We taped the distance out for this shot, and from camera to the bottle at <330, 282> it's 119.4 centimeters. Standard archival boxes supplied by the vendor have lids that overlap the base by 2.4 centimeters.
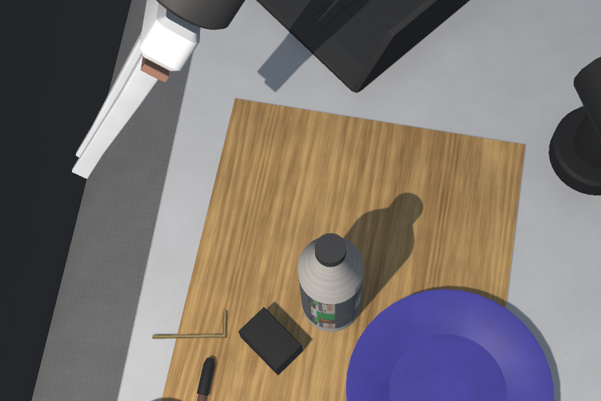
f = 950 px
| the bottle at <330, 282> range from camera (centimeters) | 119.4 |
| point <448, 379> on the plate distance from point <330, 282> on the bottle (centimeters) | 27.3 |
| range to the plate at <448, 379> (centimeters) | 134.3 |
